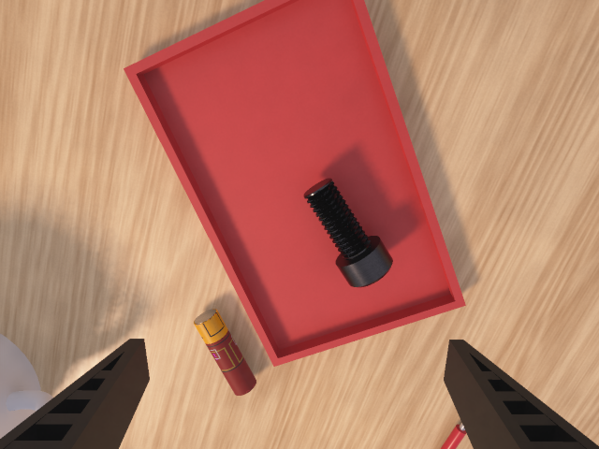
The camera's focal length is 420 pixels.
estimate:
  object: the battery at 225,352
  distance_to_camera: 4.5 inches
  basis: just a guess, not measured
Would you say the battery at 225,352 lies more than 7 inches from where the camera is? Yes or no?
Yes
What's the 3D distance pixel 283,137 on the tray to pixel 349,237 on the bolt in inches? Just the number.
2.2
